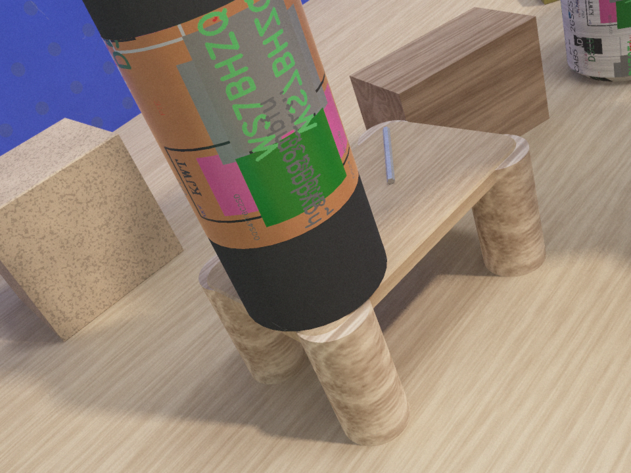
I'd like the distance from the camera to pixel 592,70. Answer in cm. 42.3 cm
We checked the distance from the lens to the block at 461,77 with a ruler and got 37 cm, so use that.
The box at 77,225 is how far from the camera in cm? 38 cm
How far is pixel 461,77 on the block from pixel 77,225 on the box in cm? 23.9 cm
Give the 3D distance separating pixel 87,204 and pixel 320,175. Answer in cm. 22 cm
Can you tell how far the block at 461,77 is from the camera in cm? 37 cm
